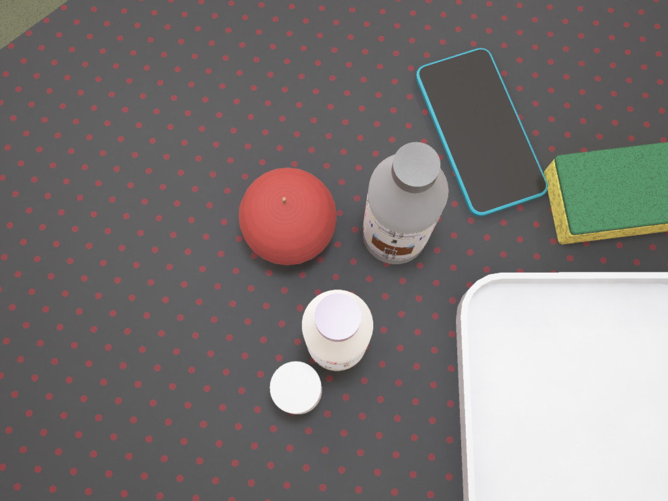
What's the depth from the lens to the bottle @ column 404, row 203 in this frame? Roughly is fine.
Looks like 47 centimeters.
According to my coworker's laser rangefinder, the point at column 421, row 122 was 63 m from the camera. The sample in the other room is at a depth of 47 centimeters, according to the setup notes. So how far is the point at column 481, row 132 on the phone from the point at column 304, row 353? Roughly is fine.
Straight line: 25 centimeters.
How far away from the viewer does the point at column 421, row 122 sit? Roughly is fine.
I think there's been a mix-up: it looks like 63 centimeters, not 63 m.
